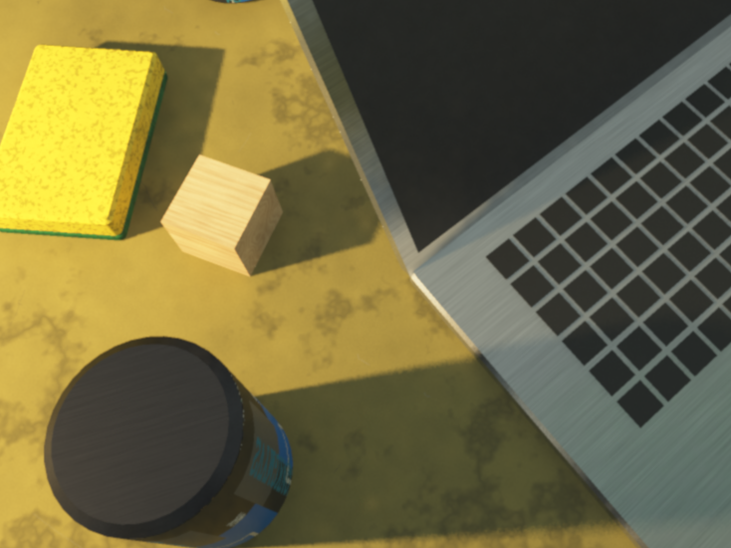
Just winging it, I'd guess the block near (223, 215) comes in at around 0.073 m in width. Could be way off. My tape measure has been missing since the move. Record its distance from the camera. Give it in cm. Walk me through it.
True size ≈ 5.1 cm
Edges: (179, 191), (269, 236)
Size in pixels = √((269 - 179)² + (236 - 191)²) = 101 px
Focal length ≈ 800 px
Distance from the camera = focal length × true size / size in pixels = 800 × 5.1 / 101 = 40.4 cm
